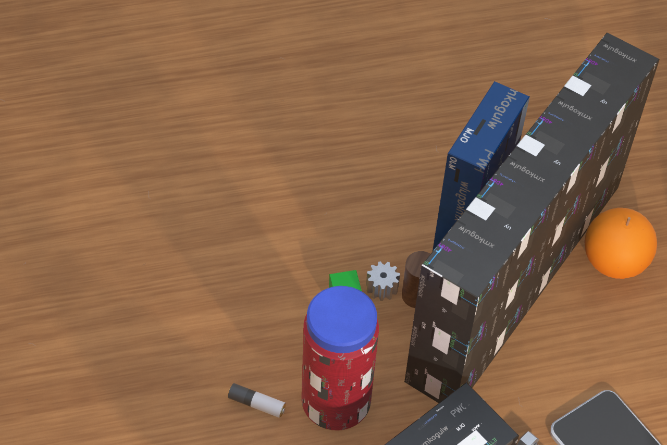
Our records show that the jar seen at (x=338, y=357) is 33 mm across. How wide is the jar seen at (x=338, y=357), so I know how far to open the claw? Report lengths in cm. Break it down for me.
True size ≈ 3.3 cm (from the question)
There's nothing to calculate: the width is 3.3 cm.
